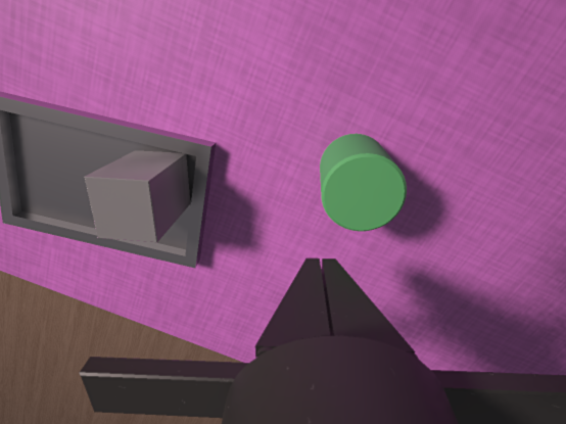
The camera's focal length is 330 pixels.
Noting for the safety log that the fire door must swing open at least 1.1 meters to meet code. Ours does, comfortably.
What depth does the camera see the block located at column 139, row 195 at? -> Relative to the camera, the block located at column 139, row 195 sits at a depth of 0.156 meters.
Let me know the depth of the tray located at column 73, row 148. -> In camera coordinates, the tray located at column 73, row 148 has a depth of 0.202 meters.
